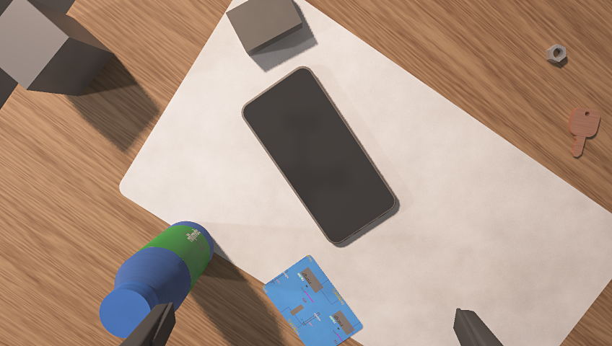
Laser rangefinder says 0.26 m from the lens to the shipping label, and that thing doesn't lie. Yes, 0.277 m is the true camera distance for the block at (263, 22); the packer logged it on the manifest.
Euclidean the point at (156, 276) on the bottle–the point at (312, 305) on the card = 0.138 m
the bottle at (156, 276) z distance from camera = 0.223 m
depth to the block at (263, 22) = 0.277 m
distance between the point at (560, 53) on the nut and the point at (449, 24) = 0.083 m
